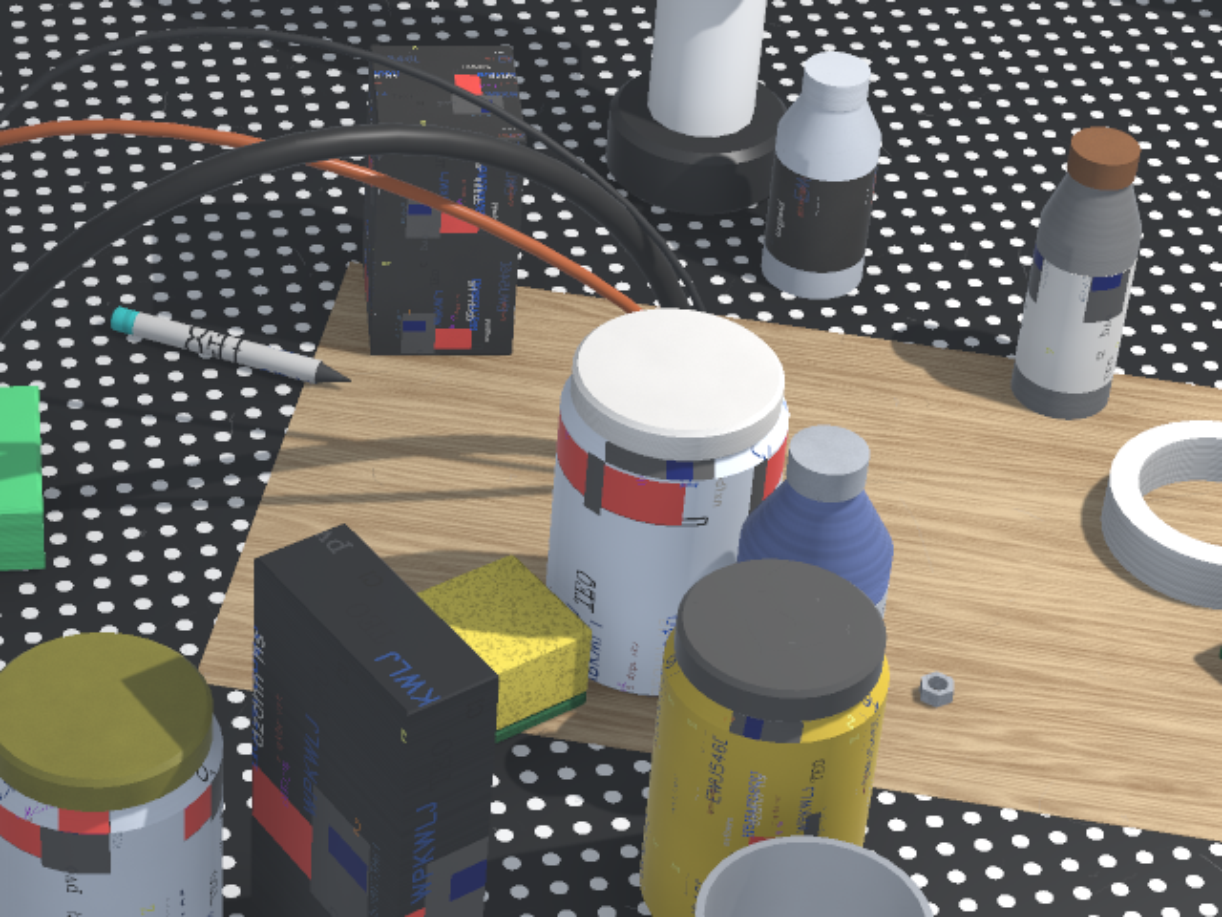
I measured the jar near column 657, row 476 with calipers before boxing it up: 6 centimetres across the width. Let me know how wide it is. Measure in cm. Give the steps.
Actual size = 6.0 cm (from the question)
Answer: 6.0 cm
